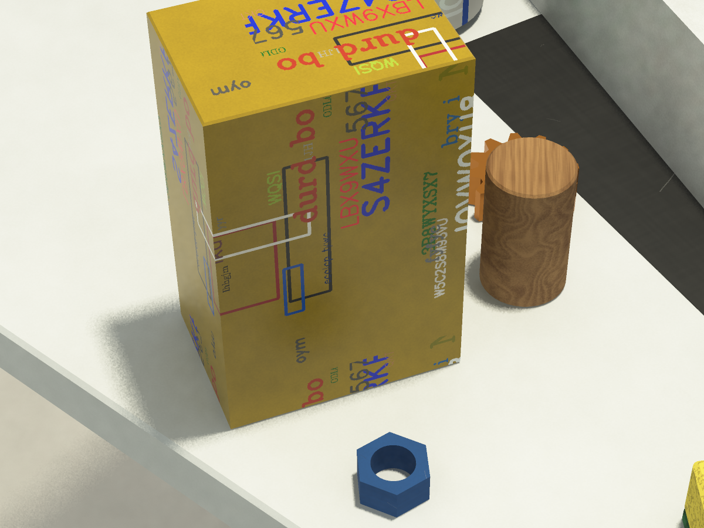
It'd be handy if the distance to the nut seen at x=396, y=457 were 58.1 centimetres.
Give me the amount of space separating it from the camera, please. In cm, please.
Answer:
roughly 63.9 centimetres
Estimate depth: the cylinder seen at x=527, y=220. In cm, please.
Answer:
roughly 66.8 centimetres
